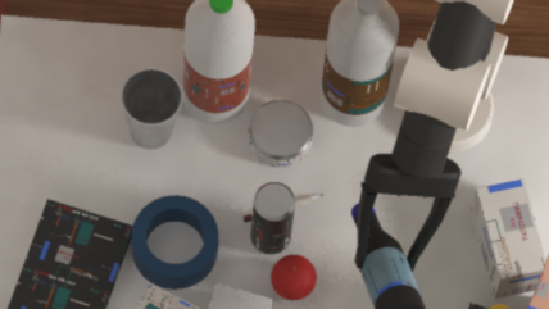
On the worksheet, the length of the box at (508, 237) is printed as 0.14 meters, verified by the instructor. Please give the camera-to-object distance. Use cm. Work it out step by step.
Real size = 14.0 cm, as given
Endpoints: (495, 185), (523, 292)
Size in the image = √((523 - 495)² + (292 - 185)²) = 111 px
Focal length ≈ 3520 px
Distance from the camera = focal length × real size / size in the image = 3520 × 14.0 / 111 = 444.0 cm
